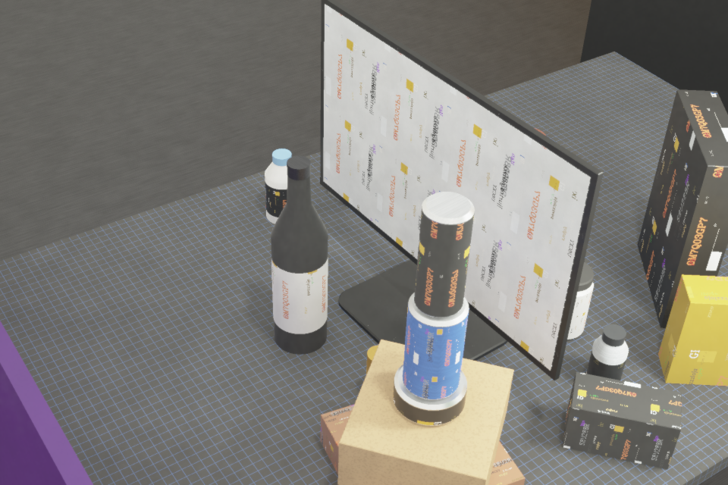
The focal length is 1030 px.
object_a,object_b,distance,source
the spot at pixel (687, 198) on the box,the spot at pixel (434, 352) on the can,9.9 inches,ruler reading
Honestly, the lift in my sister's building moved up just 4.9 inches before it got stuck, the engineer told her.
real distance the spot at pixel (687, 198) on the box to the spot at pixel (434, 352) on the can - 9.9 inches
